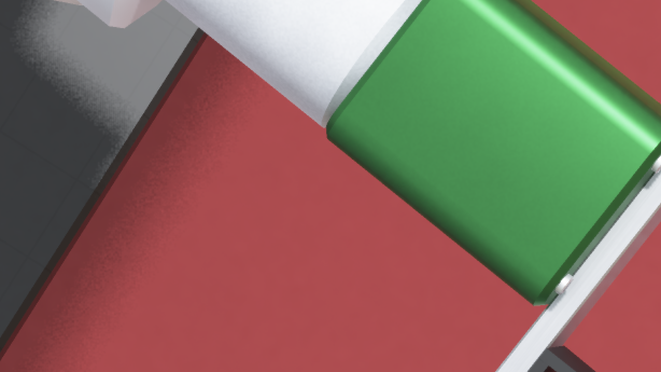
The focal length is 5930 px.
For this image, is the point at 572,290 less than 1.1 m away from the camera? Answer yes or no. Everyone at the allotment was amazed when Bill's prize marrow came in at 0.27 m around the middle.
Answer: no
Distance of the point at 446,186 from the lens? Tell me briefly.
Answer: The depth is 1.29 m.
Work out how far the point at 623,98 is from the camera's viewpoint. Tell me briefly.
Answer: The point at 623,98 sits about 1.29 m away.
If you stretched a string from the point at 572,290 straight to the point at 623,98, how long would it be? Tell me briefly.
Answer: 0.04 m
